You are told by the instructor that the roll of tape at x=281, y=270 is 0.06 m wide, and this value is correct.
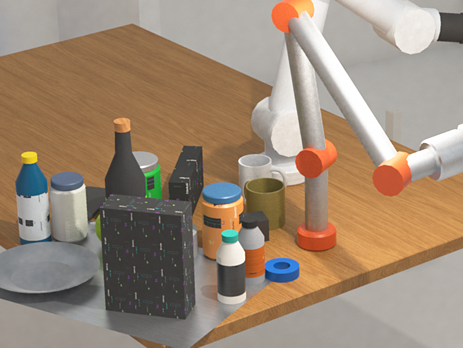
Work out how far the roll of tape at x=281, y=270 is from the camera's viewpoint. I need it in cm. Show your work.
Actual size = 6.0 cm (from the question)
Opposite edges: (265, 270), (299, 270)
Size in the image = 299 - 265 = 34 px
Focal length ≈ 1750 px
Distance from the camera = focal length · actual size / size in the image = 1750 · 6.0 / 34 = 308.8 cm
